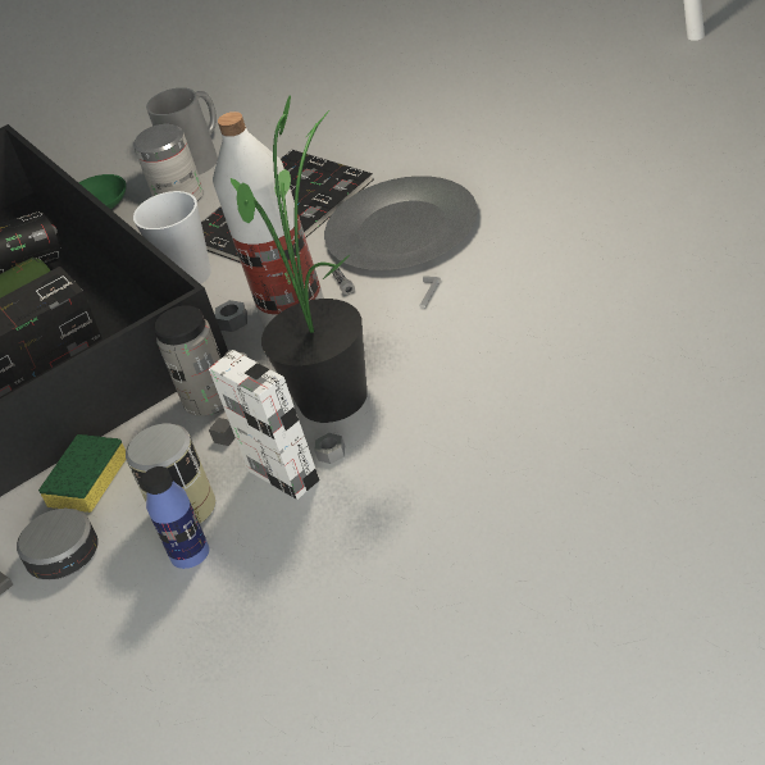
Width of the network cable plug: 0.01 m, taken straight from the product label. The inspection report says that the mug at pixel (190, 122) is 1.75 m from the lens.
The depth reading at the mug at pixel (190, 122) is 1.75 m.
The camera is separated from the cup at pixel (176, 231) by 1.57 m.
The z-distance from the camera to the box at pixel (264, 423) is 1.31 m.
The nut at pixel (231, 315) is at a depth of 1.55 m.
